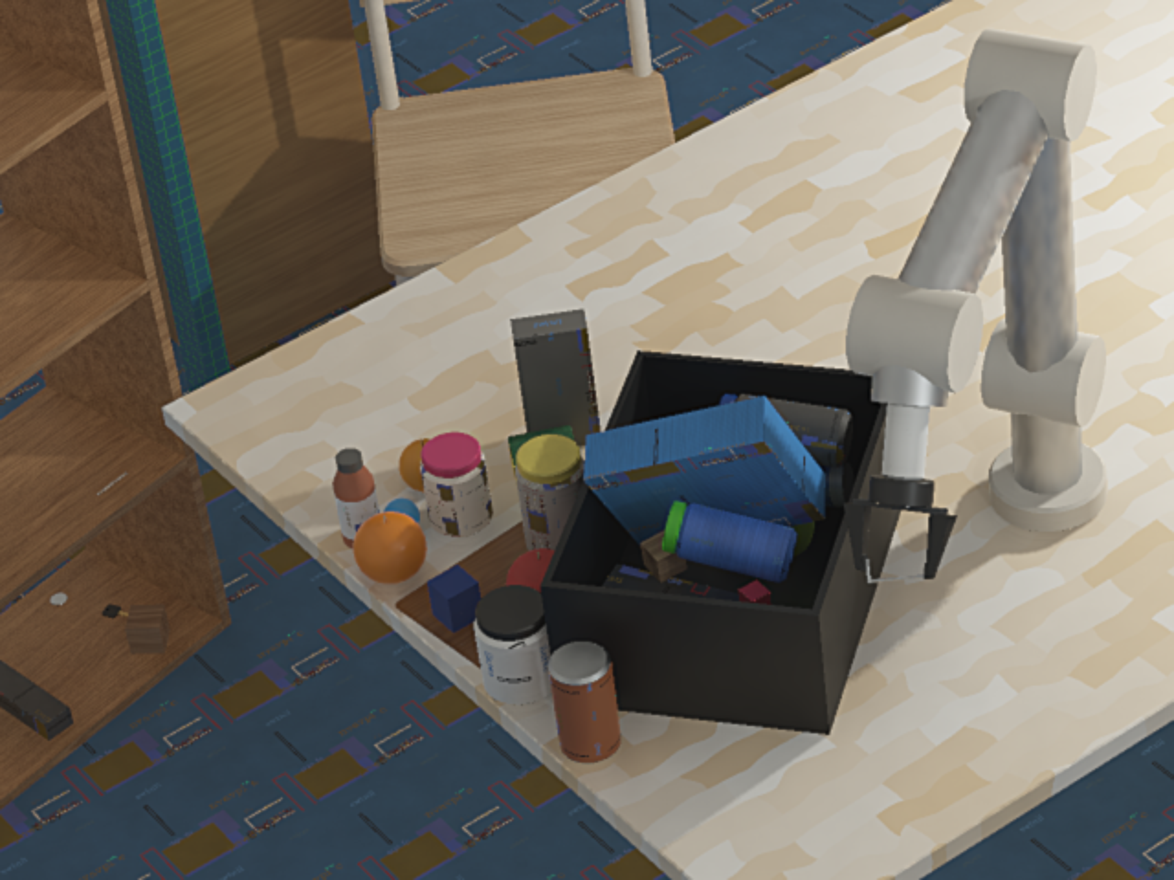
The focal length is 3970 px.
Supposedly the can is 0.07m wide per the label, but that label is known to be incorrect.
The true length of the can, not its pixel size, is 0.13m.
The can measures 0.06m across.
